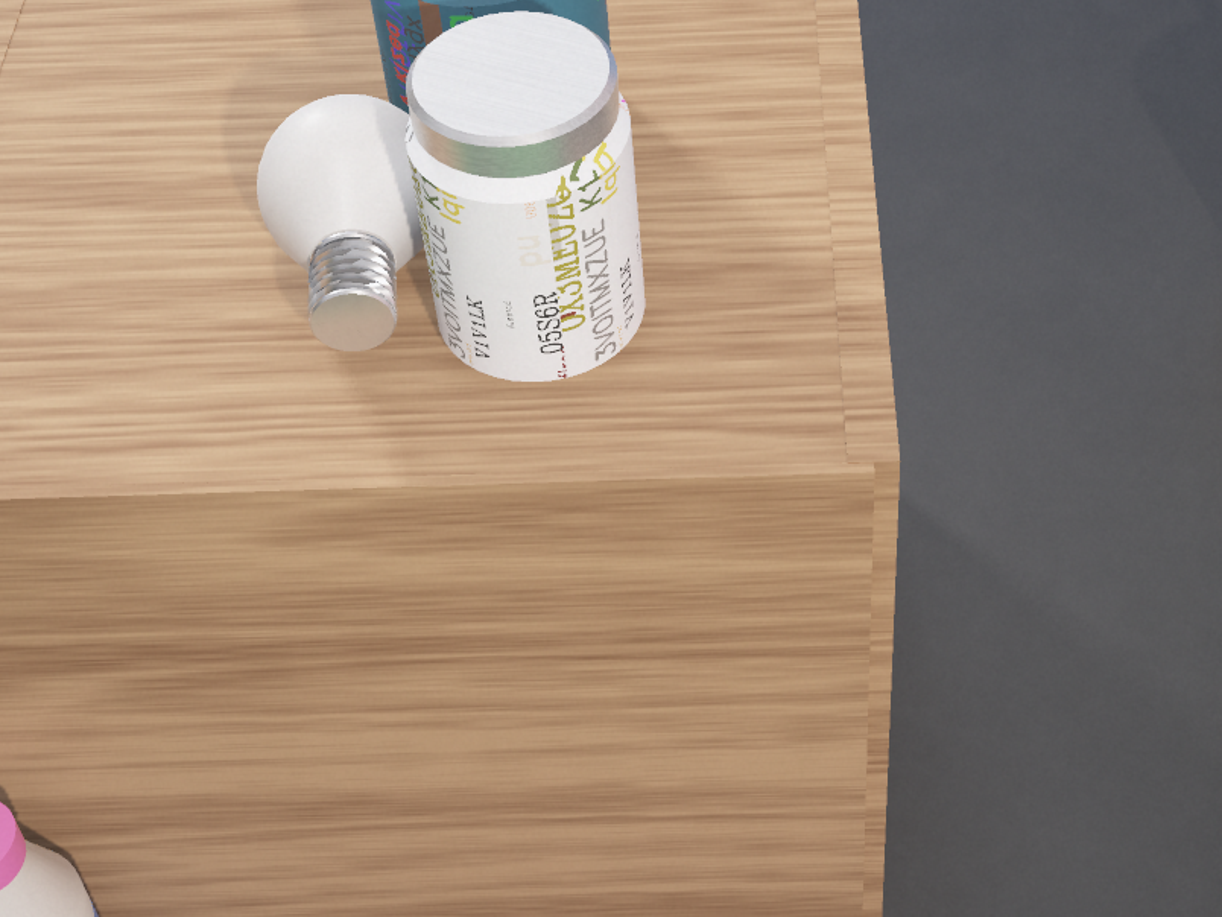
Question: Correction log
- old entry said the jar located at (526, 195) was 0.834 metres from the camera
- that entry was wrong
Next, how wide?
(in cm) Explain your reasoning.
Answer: Distance: about 60.6 cm
Edge pixels: (417, 205), (634, 187)
Apparent size = sqrt((634 - 417)^2 + (205 - 187)^2) = 218 px
Focal length: about 2160 px
Real size = distance * apparent size / focal length = 60.6 * 218 / 2160 = 6.1 cm
